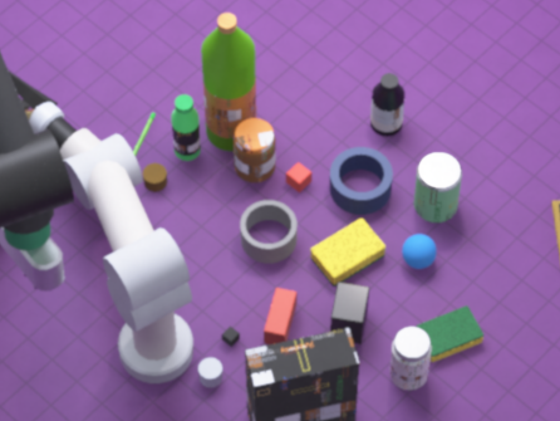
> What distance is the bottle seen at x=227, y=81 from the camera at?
Looks like 3.31m.
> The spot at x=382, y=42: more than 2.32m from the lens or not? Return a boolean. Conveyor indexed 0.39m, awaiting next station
True
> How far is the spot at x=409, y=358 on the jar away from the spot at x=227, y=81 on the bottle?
0.55m
